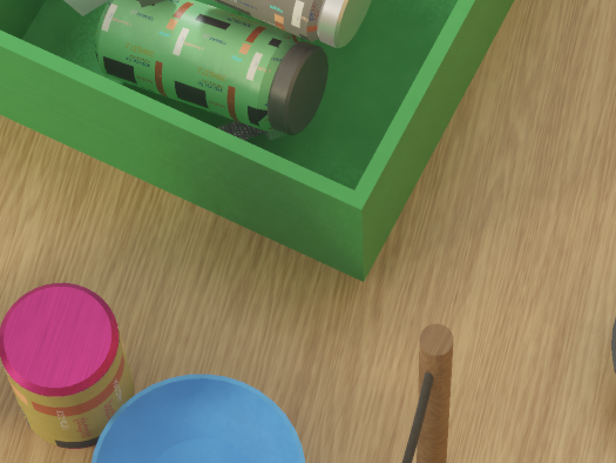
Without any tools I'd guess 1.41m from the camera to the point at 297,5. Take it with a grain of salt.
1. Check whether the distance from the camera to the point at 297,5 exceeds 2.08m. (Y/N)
N
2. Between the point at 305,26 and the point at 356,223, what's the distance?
0.13m
